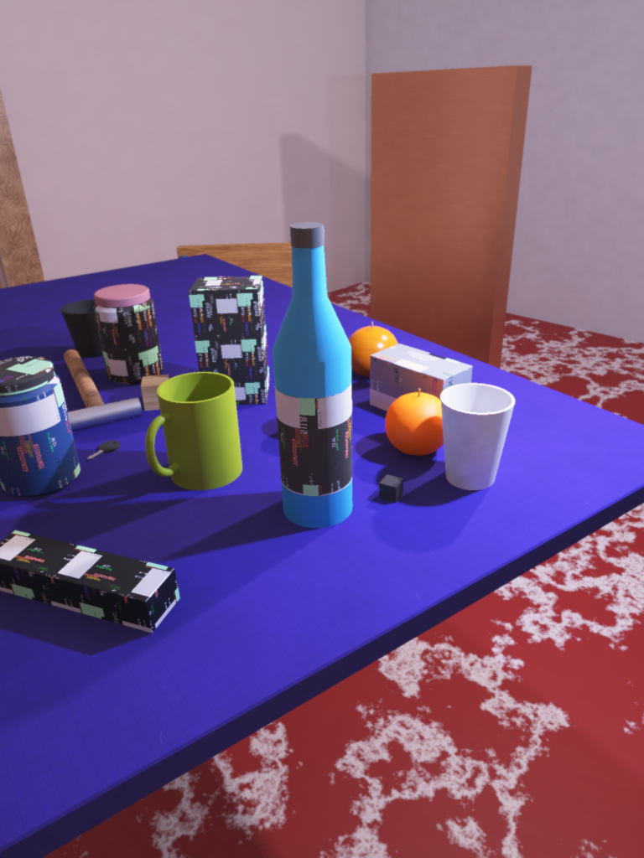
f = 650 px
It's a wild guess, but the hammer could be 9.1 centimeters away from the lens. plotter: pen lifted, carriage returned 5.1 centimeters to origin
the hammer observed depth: 92.1 centimeters
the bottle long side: 30.4 centimeters
